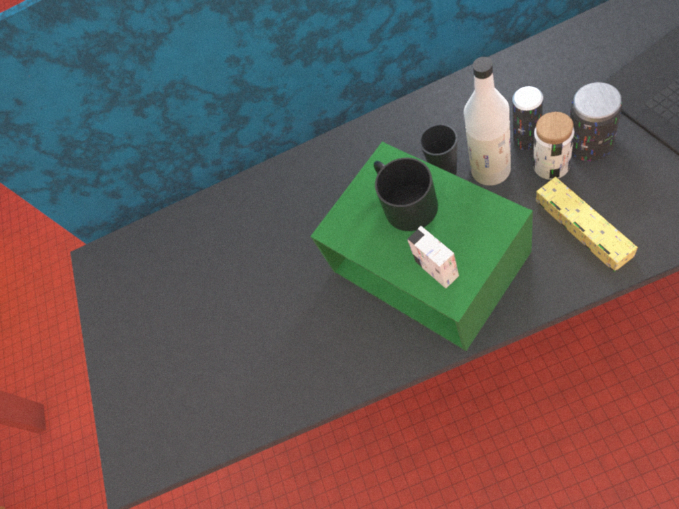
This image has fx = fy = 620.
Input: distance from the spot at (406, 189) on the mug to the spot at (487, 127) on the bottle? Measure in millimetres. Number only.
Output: 172
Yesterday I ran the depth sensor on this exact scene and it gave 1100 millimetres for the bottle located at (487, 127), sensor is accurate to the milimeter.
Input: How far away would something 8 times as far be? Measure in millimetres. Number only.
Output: 8800
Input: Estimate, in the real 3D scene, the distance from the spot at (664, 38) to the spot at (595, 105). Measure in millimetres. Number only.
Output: 331
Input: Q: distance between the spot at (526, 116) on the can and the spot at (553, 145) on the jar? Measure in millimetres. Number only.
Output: 85
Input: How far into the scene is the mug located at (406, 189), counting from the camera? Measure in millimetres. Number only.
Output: 1123
